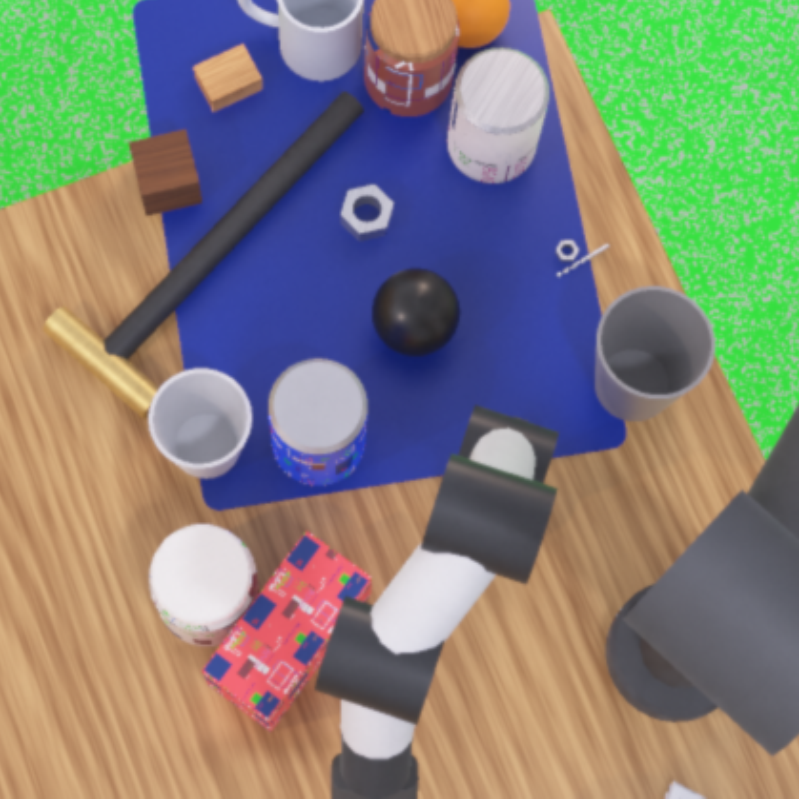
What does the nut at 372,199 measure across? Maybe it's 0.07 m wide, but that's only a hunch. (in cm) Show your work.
Distance ≈ 160.5 cm
Edge pixels: (342, 213), (391, 213)
Apparent size = 391 - 342 = 49 px
Focal length ≈ 1970 px
True size = distance * apparent size / focal length = 160.5 * 49 / 1970 = 4.0 cm
